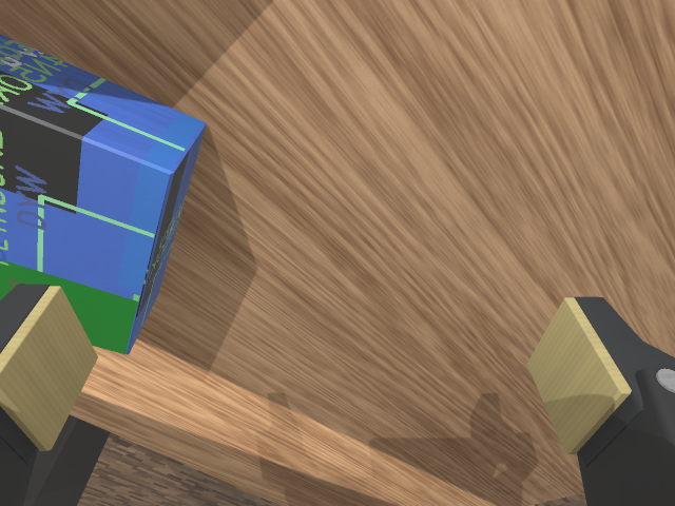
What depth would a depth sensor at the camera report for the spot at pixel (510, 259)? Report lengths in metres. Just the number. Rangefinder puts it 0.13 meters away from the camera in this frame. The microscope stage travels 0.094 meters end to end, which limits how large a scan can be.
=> 0.13
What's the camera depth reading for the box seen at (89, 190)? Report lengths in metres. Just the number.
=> 0.087
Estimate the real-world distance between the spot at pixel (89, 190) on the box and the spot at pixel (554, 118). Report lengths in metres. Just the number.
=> 0.107
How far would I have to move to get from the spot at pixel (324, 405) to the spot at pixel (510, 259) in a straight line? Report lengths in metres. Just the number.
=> 0.106
